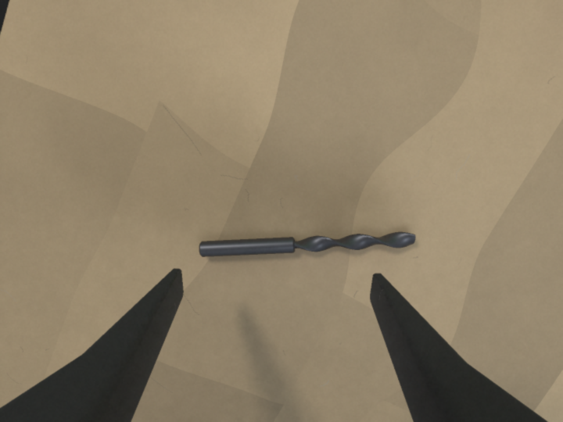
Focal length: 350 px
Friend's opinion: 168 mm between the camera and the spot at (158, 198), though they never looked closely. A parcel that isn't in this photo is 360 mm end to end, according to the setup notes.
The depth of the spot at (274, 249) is 137 mm.
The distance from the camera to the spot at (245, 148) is 137 mm.
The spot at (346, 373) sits 153 mm from the camera.
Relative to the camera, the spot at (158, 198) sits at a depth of 142 mm.
